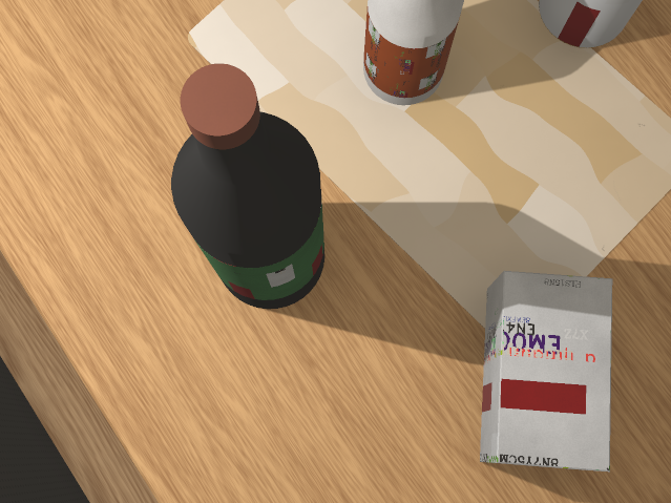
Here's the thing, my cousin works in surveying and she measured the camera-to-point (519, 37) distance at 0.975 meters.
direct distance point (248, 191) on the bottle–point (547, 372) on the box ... 0.339 meters
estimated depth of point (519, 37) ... 0.975 meters
